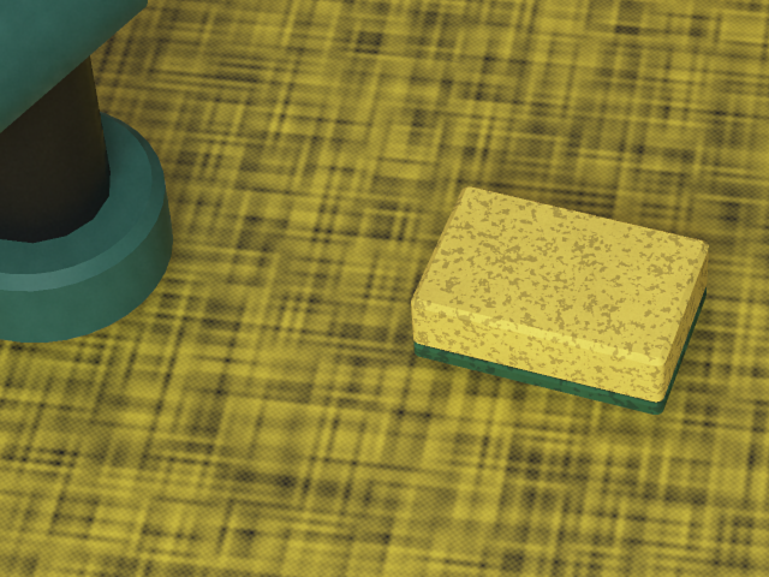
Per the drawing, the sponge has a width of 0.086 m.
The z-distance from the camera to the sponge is 1.354 m.
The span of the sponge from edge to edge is 0.086 m.
